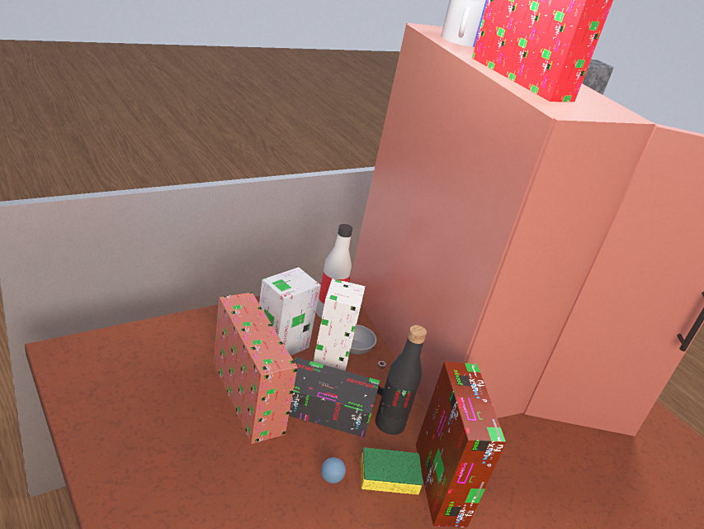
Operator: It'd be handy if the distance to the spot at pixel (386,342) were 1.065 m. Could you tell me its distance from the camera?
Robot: 1.433 m
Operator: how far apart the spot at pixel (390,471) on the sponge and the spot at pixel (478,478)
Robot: 0.167 m
